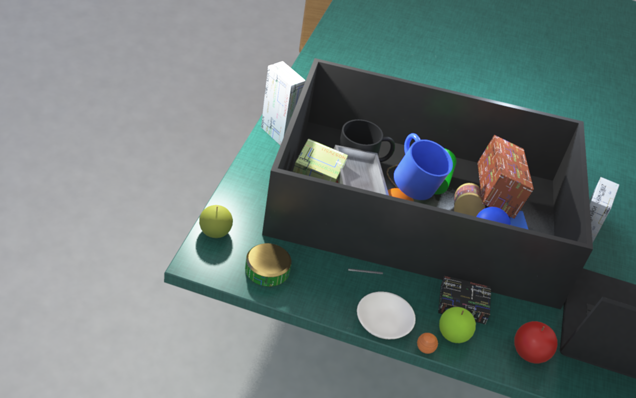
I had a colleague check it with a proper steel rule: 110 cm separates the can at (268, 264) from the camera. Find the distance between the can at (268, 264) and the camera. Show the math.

Depth ≈ 110.0 cm (from the question)
Answer: 110.0 cm
